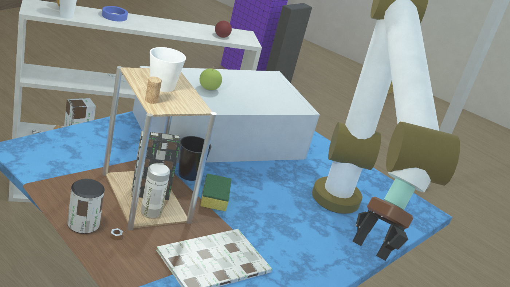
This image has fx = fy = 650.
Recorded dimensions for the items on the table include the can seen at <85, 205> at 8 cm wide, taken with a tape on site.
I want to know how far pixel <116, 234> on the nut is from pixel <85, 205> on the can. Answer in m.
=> 0.12 meters
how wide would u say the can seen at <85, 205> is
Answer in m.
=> 0.08 meters
